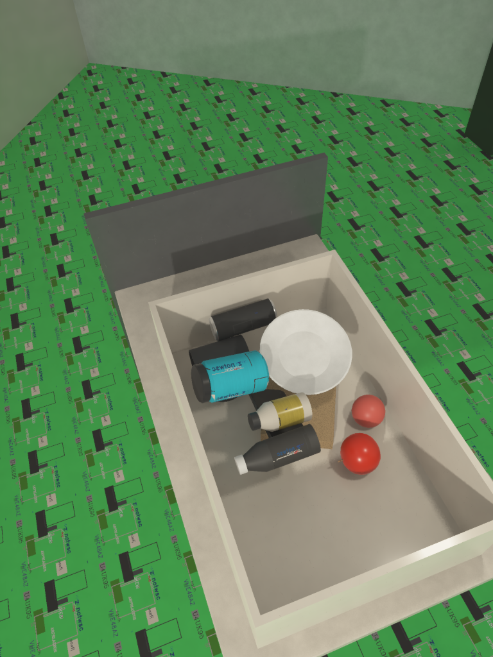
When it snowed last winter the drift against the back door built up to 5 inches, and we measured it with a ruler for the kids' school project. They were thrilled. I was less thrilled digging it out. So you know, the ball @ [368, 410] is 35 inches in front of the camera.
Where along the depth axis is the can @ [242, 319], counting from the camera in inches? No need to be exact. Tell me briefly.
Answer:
38 inches.
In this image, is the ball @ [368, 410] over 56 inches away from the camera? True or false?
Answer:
false
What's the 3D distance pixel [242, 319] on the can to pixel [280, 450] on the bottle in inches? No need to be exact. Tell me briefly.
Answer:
11 inches
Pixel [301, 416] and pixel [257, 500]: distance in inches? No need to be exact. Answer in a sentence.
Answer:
It comes to 6 inches.
